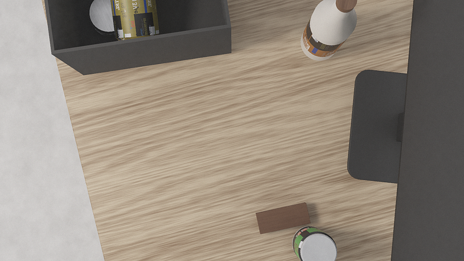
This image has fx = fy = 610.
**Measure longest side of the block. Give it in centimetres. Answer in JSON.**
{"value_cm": 10}

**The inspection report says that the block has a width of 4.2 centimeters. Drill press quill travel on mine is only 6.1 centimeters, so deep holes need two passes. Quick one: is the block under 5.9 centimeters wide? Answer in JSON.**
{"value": true}

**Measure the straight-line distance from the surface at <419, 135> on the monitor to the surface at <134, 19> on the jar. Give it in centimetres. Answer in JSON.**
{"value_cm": 54.7}

